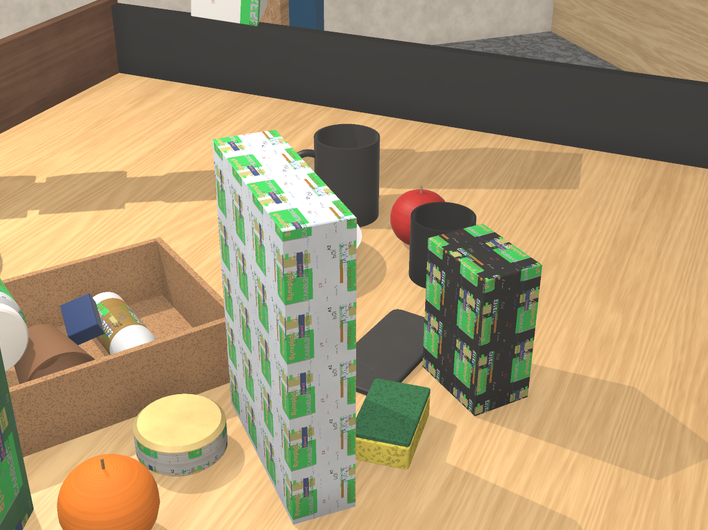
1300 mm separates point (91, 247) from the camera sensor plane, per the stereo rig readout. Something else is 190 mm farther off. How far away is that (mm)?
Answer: 1490 mm.
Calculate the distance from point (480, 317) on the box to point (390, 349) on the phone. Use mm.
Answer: 168 mm.
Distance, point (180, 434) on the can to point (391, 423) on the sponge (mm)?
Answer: 194 mm.
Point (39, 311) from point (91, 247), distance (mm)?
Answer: 203 mm.
